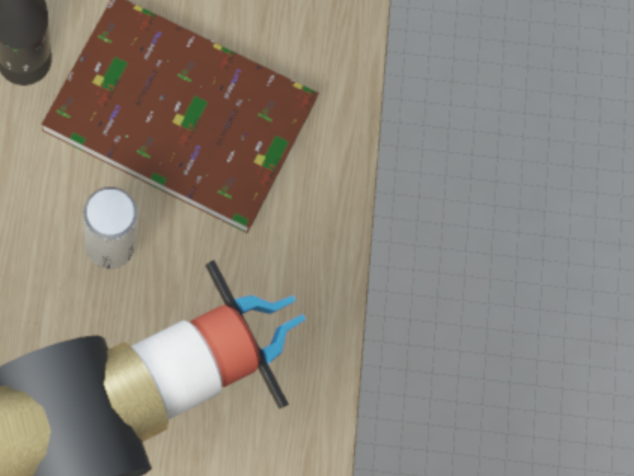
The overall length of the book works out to 0.24m.
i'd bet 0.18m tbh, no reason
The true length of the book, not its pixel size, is 0.24m.
